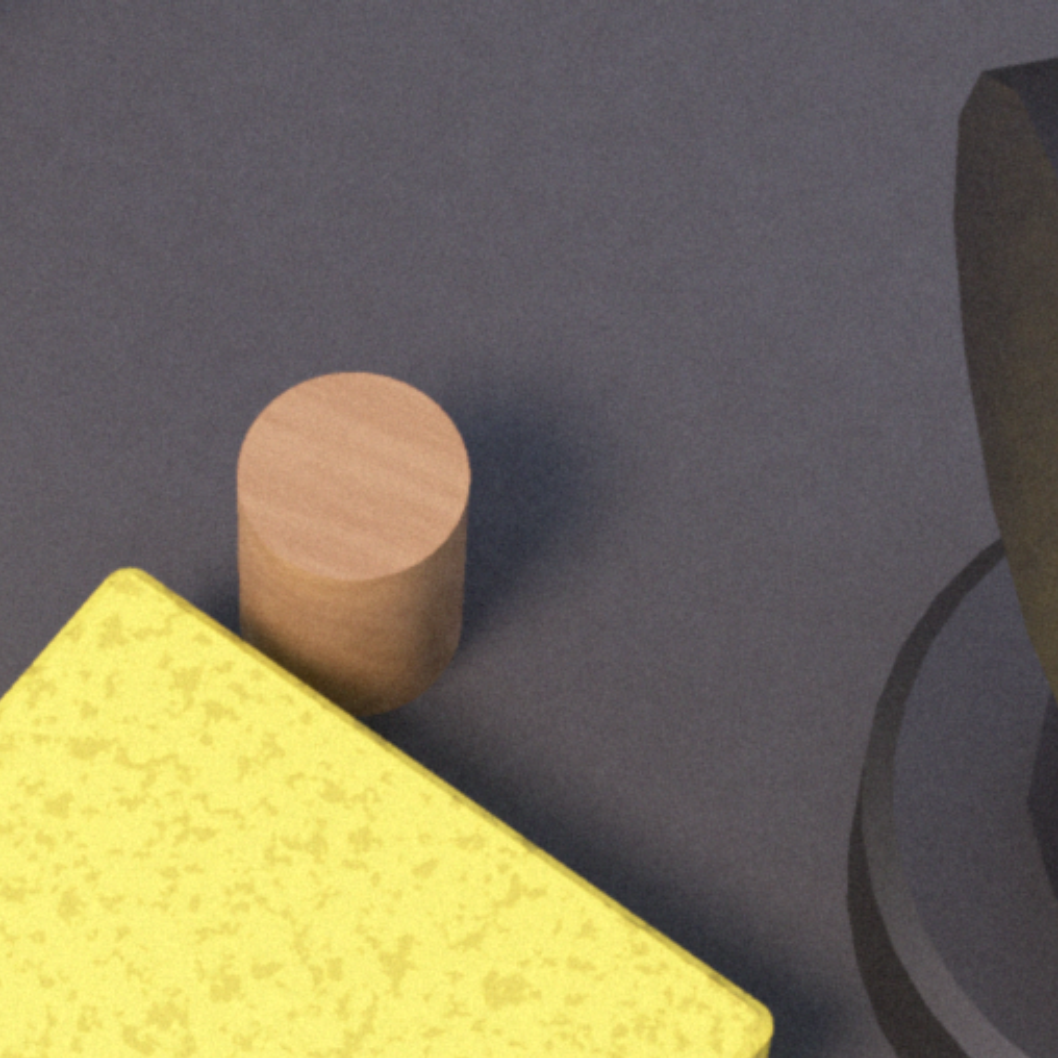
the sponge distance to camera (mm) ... 899
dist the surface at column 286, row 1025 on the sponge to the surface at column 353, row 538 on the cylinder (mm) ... 70
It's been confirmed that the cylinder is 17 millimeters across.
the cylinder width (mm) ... 17
